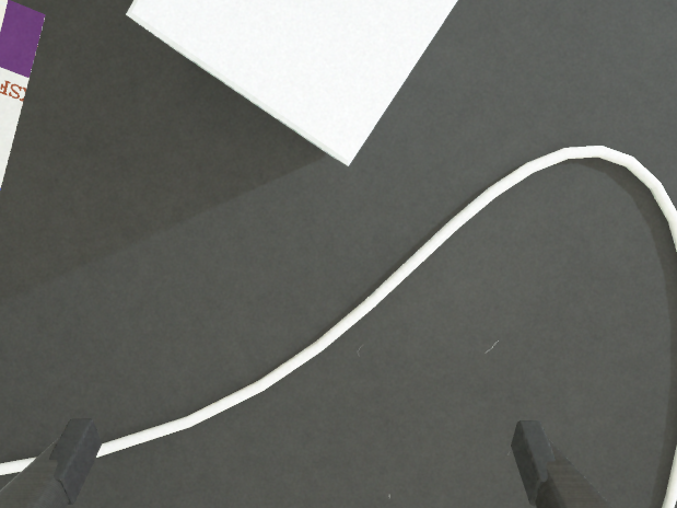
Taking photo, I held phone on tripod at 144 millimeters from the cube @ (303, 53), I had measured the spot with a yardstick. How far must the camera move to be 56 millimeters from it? 88 millimeters
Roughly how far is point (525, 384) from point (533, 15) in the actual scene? 172 millimeters
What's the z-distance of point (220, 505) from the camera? 258 millimeters
